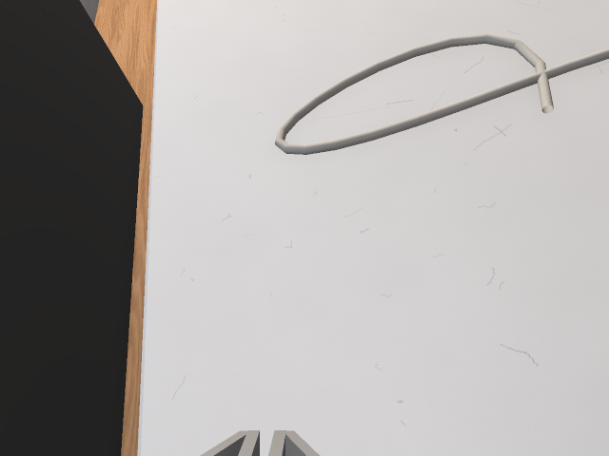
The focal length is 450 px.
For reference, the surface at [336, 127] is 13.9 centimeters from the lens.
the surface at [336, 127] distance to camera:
13.9 centimeters
